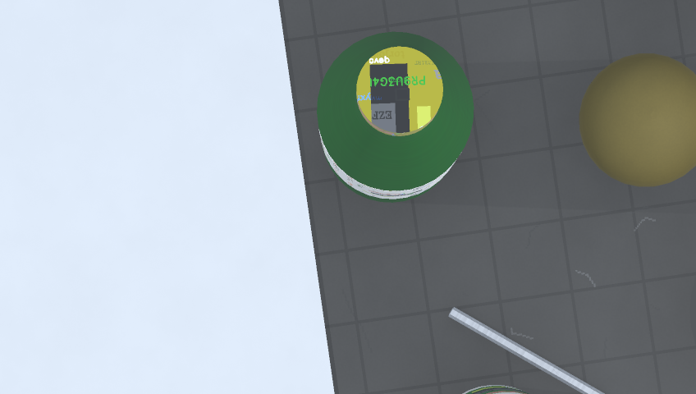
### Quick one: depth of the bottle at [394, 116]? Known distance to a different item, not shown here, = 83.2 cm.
~88.6 cm.

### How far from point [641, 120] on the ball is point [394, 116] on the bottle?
~20.4 cm.

